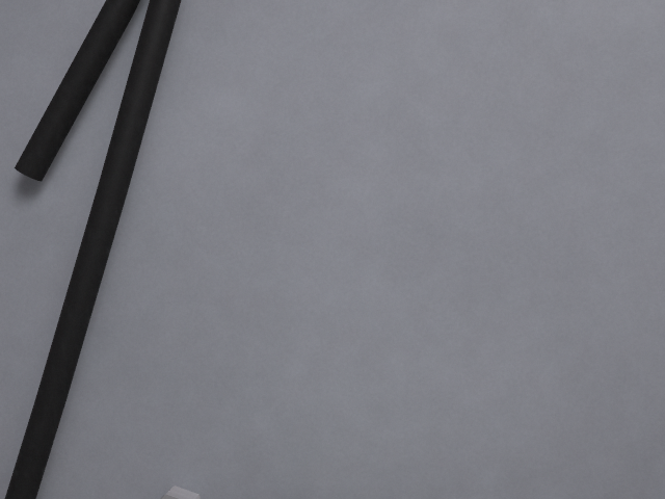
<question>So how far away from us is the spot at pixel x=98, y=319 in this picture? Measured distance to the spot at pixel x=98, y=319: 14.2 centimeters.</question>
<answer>The answer is 14.2 centimeters.</answer>
